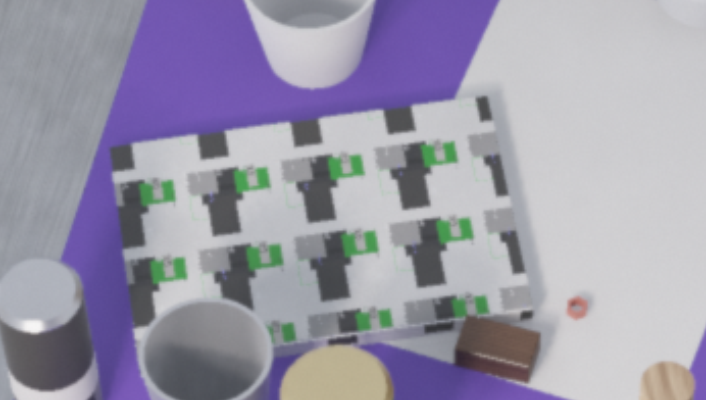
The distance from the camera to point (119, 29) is 3.45 m.
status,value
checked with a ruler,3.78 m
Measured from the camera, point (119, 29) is 3.78 m away.
